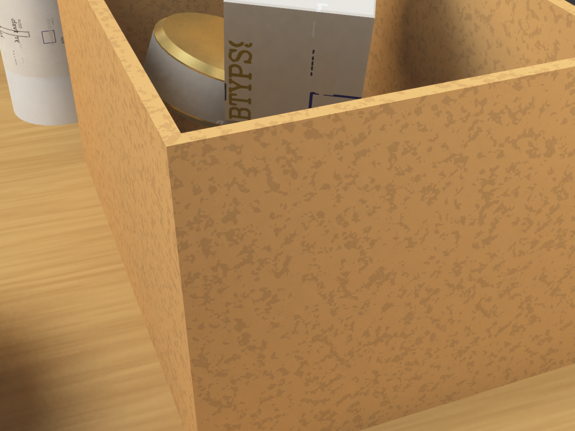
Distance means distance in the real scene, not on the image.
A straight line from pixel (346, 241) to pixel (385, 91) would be 26 centimetres long.
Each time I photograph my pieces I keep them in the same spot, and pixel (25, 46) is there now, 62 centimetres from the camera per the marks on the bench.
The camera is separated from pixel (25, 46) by 62 centimetres.
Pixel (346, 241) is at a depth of 34 centimetres.
